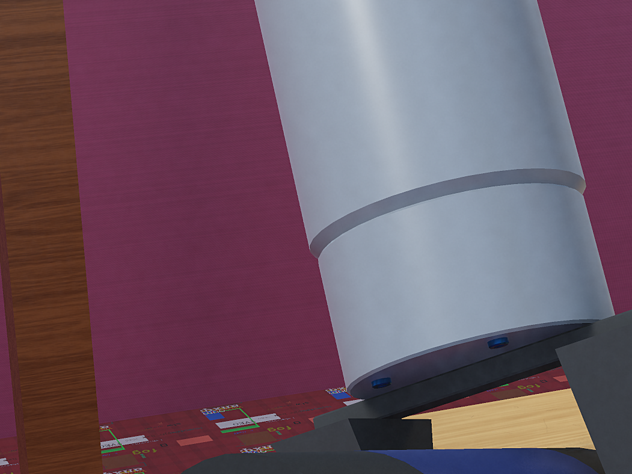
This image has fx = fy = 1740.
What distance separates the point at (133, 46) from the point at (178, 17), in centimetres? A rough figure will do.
10 centimeters
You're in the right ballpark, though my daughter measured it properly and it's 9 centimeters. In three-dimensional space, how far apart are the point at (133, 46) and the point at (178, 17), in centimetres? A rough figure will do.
9 centimeters
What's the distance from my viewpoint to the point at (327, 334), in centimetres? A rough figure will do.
307 centimeters
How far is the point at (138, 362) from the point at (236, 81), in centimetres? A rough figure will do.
51 centimeters
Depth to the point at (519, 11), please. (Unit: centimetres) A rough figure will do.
38 centimeters
